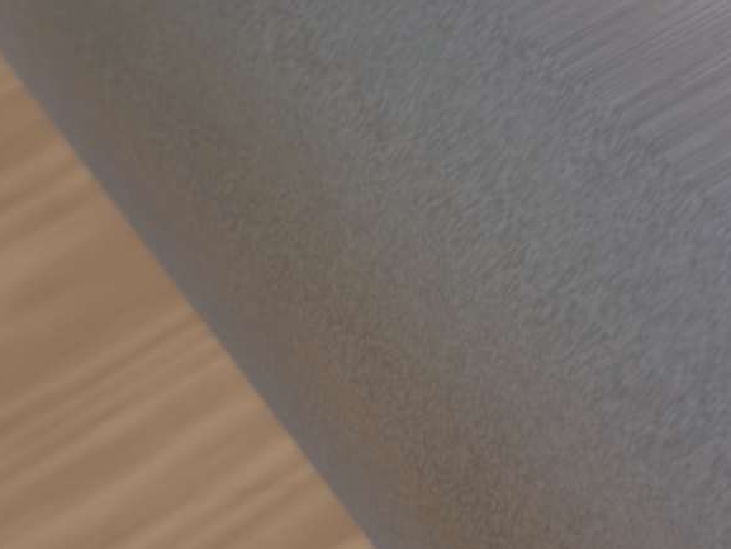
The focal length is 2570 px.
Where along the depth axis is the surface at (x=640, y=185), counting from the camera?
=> approx. 0.178 m
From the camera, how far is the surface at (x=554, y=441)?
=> approx. 0.175 m
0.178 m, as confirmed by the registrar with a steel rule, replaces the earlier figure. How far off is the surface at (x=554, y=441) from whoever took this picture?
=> 0.178 m
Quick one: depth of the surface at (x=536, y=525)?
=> approx. 0.179 m
